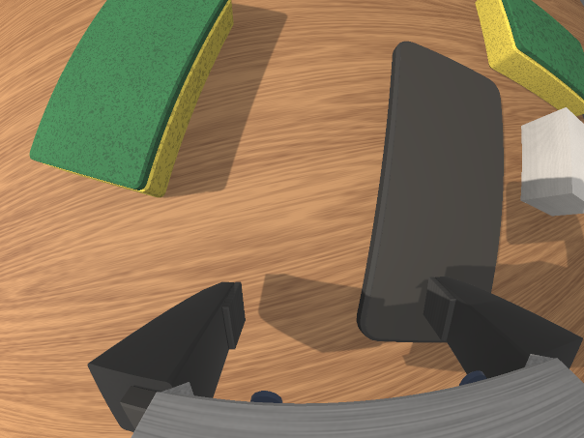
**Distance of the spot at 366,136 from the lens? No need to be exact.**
12 cm

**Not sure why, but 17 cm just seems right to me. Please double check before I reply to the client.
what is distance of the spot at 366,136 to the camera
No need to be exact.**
12 cm

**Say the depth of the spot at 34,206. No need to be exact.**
10 cm

